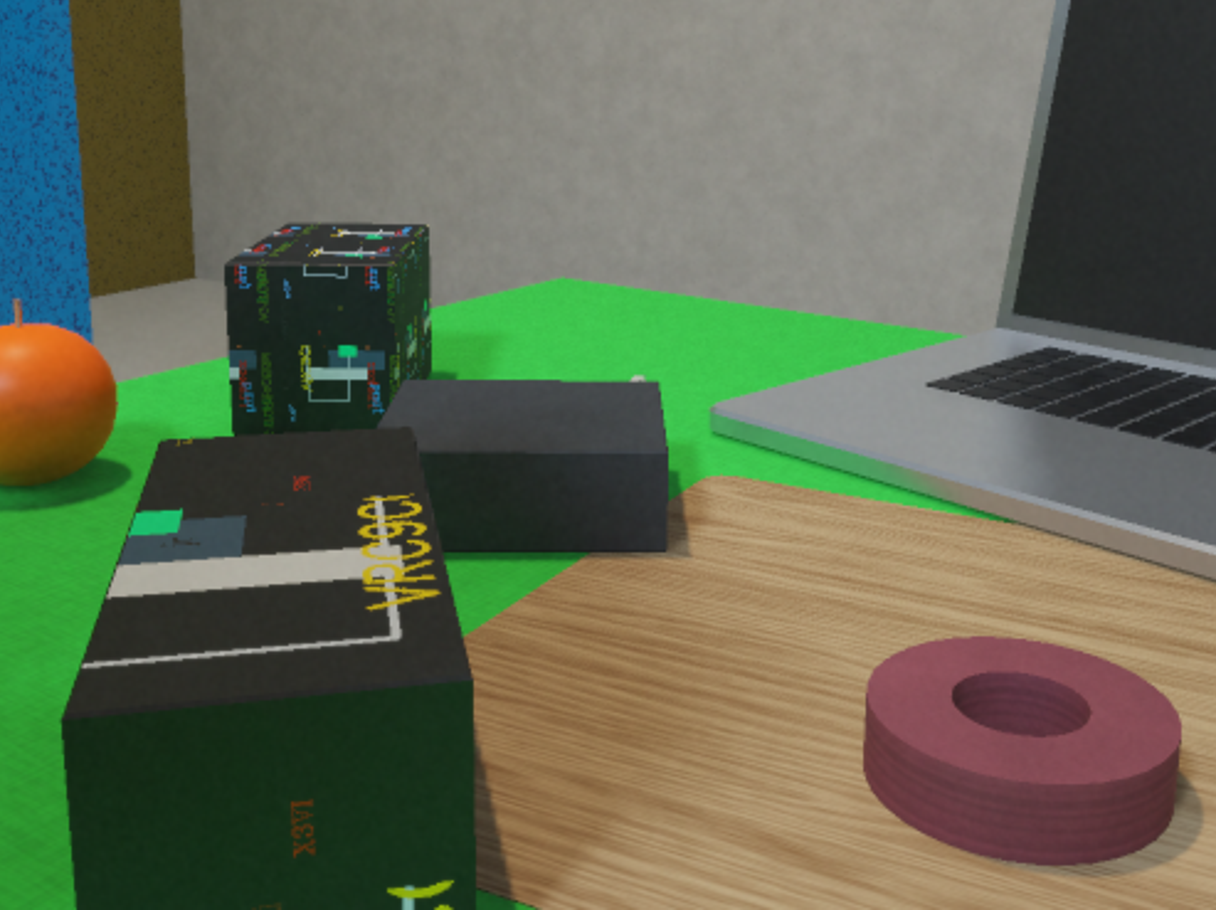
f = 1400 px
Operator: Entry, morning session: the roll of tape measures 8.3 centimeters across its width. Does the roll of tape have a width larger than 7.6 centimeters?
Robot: yes
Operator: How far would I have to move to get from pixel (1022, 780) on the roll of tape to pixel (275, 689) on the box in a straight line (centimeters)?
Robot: 18.7 centimeters
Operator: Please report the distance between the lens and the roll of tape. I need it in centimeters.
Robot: 35.7 centimeters from the camera.
